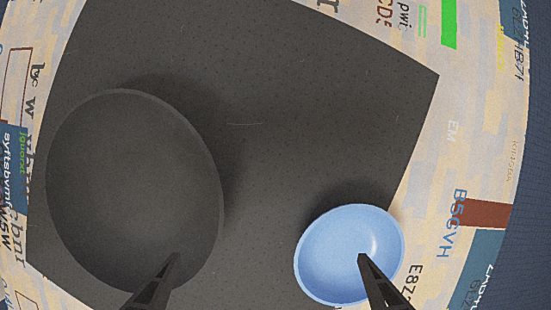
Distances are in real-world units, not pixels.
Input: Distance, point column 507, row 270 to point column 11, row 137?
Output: 203.9 cm
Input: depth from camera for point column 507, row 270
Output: 114.2 cm
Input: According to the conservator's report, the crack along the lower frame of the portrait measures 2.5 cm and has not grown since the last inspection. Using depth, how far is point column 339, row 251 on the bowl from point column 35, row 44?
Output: 37.5 cm
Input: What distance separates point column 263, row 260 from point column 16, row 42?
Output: 36.6 cm
